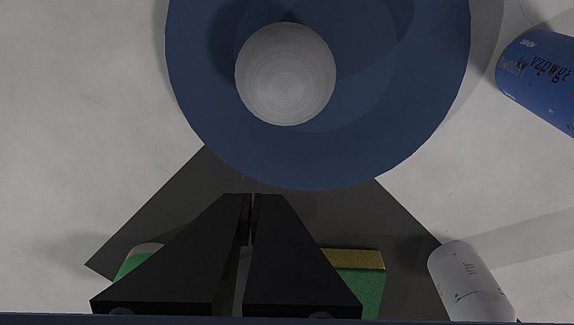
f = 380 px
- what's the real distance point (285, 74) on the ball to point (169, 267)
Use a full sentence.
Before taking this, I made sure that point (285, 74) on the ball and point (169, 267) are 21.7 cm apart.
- The Euclidean distance from point (285, 74) on the ball to point (169, 267) measures 21.7 cm.
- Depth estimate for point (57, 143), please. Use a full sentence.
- The depth of point (57, 143) is 43.9 cm.
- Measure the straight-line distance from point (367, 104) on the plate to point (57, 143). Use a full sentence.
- The vector from point (367, 104) on the plate to point (57, 143) has a length of 35.3 cm.
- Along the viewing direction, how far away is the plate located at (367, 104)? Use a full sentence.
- Along the camera's viewing axis, the plate located at (367, 104) is 41 cm out.
